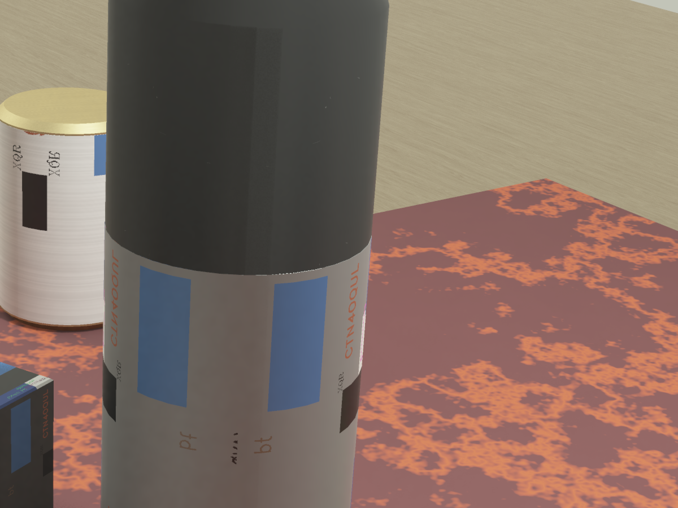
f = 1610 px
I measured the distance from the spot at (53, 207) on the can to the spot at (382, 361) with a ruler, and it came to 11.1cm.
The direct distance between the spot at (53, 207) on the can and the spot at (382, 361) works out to 11.1cm.
